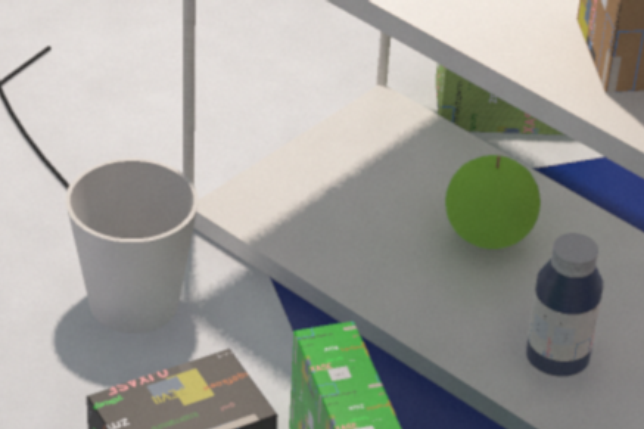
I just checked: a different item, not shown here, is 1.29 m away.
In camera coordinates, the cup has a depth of 1.45 m.
